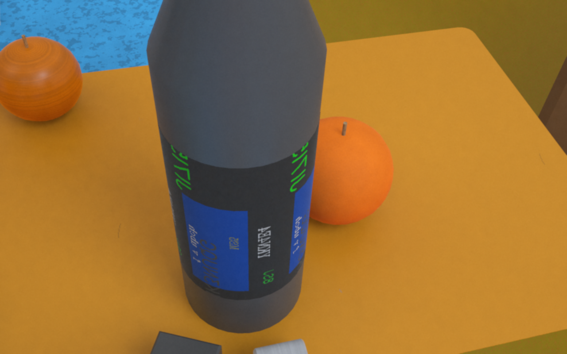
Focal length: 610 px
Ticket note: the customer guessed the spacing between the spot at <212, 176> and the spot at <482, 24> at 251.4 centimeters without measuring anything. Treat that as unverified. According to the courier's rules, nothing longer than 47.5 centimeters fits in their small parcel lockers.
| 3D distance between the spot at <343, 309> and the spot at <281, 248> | 9.2 centimeters |
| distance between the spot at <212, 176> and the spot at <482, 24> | 217.6 centimeters |
